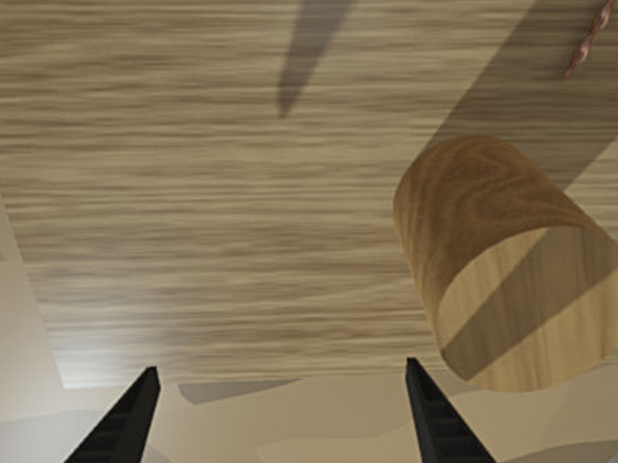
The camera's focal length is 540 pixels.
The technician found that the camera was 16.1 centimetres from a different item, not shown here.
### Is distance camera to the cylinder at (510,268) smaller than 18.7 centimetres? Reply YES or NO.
YES.

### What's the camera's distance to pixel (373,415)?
25.9 centimetres.

